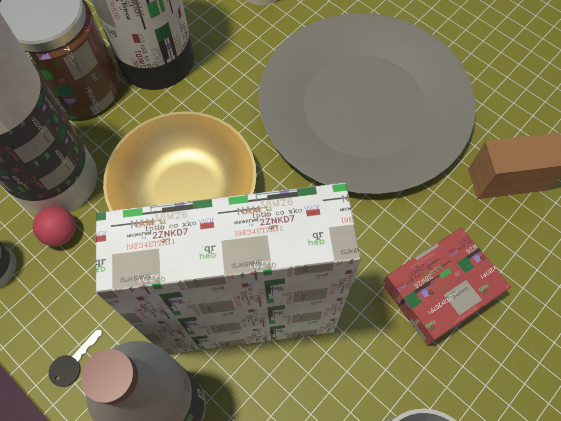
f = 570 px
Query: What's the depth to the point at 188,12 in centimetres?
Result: 70.1 centimetres.
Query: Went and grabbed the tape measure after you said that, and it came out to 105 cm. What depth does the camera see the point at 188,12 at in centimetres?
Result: 105 centimetres.
